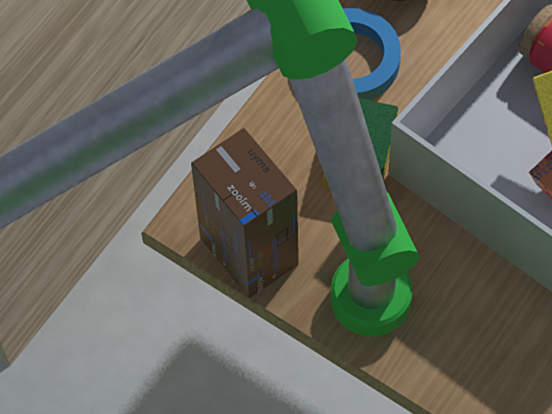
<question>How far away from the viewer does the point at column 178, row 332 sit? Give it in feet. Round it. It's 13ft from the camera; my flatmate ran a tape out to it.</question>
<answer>13ft</answer>
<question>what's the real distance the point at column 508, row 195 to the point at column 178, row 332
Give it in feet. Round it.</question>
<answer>4ft</answer>
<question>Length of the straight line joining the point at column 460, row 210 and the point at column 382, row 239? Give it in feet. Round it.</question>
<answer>1ft</answer>
